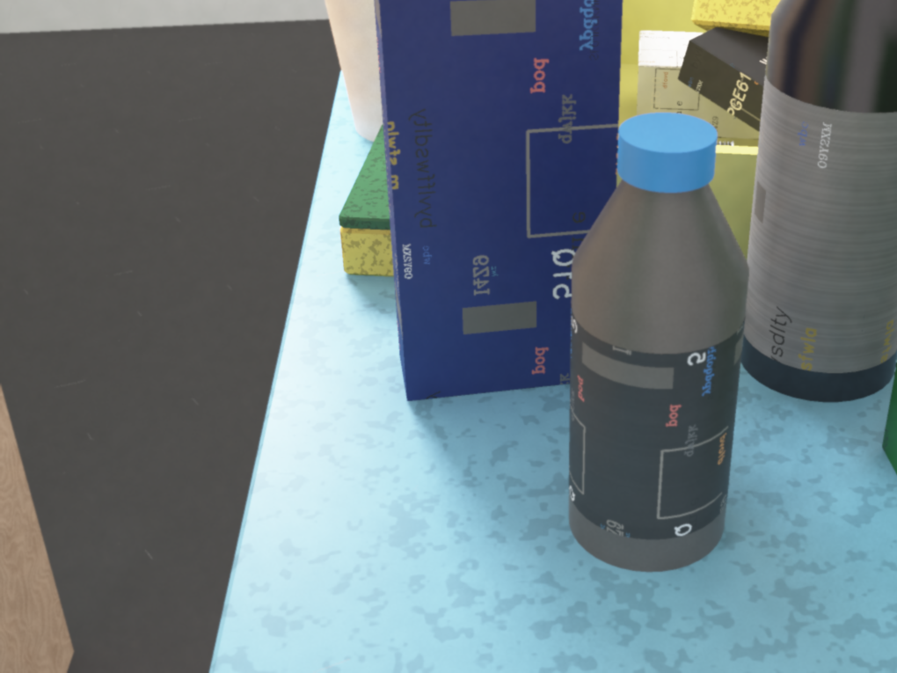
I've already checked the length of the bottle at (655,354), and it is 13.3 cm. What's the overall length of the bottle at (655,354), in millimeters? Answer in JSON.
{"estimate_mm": 133}
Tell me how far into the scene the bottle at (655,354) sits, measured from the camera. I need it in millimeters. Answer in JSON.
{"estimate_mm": 335}
